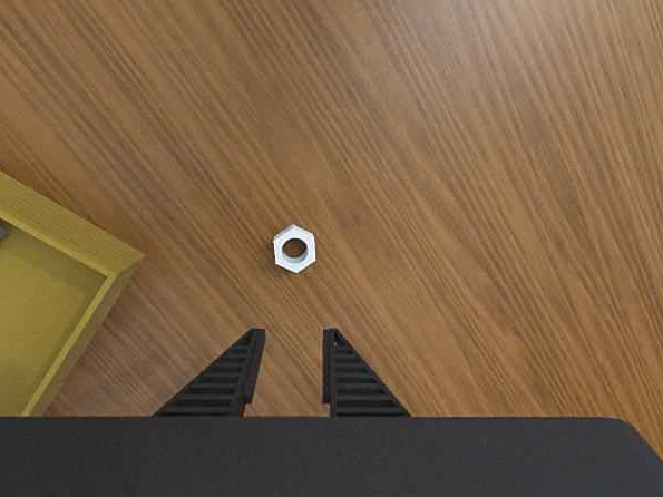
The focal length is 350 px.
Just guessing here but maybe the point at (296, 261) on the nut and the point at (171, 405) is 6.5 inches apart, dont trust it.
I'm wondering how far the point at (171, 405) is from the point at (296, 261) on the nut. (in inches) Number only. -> 3.7
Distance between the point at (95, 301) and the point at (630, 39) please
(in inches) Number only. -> 10.8
